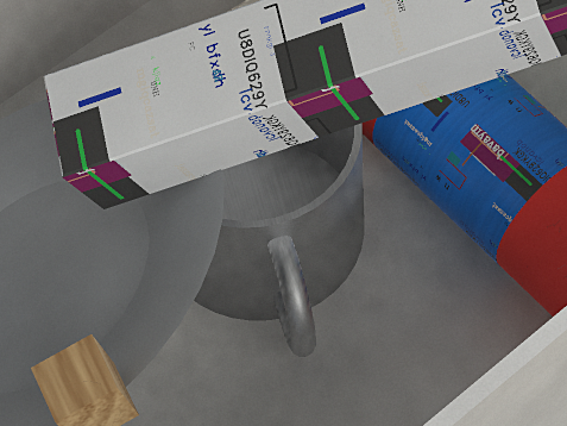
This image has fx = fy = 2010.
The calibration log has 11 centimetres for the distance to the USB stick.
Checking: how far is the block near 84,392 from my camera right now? ~67.8 centimetres
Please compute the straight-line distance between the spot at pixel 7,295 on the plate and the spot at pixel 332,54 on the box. ~16.7 centimetres
